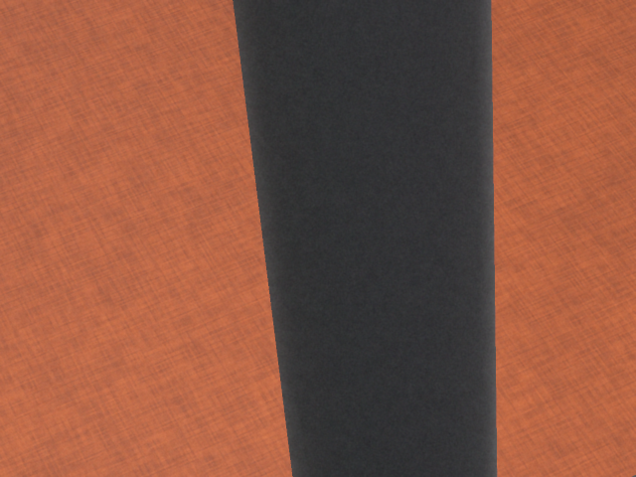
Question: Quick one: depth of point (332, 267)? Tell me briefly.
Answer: The z-distance from the camera to point (332, 267) is 61.3cm.

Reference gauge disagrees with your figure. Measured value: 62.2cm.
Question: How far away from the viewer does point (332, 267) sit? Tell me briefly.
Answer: Point (332, 267) sits 62.2cm from the camera.

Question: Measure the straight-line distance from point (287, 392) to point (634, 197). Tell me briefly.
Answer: A string stretched from point (287, 392) to point (634, 197) would measure 157cm.

